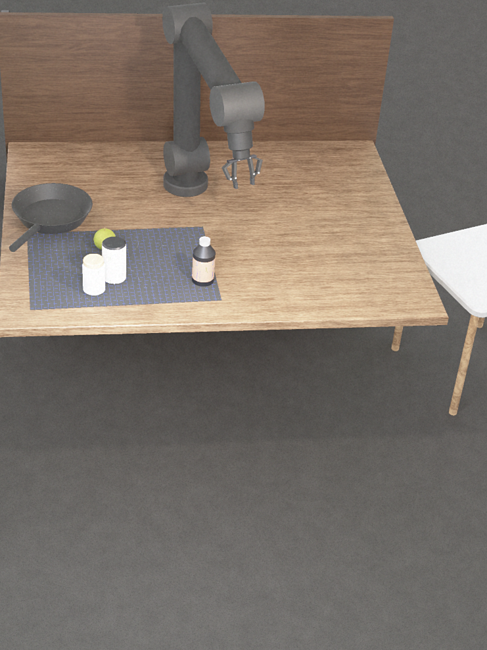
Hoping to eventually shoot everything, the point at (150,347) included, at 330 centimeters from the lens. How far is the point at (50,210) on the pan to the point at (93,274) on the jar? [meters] Just about 0.46 m.
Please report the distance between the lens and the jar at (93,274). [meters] The depth is 3.15 m.
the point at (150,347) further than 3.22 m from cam Yes
